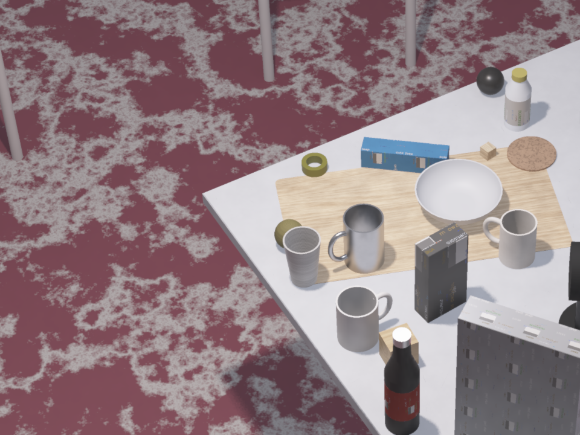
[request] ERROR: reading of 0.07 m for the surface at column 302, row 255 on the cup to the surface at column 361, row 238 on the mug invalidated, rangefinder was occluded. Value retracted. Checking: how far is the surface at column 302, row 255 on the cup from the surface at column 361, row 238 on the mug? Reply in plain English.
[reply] approx 0.11 m
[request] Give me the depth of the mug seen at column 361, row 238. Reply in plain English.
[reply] Maybe 3.33 m.
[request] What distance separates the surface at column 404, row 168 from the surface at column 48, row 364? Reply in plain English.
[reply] approx 1.1 m
